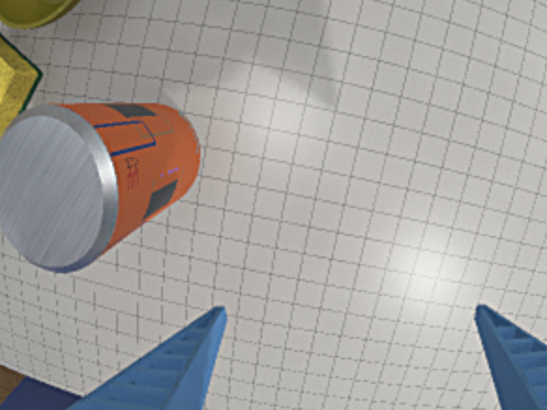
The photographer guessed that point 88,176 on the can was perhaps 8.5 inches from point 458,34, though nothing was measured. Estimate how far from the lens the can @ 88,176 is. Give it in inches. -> 5.5 inches
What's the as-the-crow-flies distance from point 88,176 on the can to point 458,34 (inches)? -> 8.7 inches
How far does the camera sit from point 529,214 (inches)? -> 9.6 inches
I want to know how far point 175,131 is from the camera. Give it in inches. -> 8.6 inches
